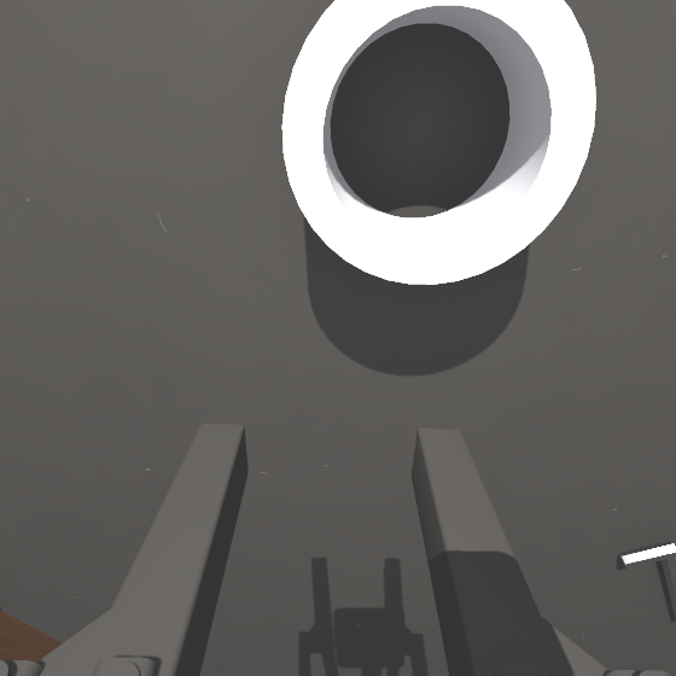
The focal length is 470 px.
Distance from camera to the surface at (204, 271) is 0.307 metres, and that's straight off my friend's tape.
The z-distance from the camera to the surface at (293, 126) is 0.206 metres.
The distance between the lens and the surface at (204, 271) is 0.307 metres.
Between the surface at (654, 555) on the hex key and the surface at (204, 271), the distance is 0.442 metres.
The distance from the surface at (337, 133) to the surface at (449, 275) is 0.105 metres.
